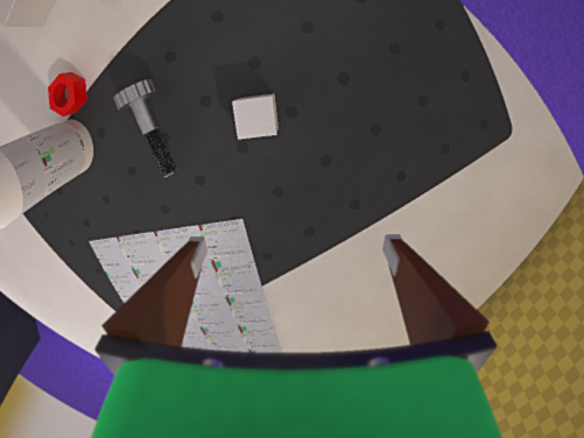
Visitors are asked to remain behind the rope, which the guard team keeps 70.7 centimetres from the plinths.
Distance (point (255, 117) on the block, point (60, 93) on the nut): 21.4 centimetres
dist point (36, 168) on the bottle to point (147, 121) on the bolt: 10.5 centimetres
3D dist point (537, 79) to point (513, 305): 102.1 centimetres
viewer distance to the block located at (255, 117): 20.3 centimetres
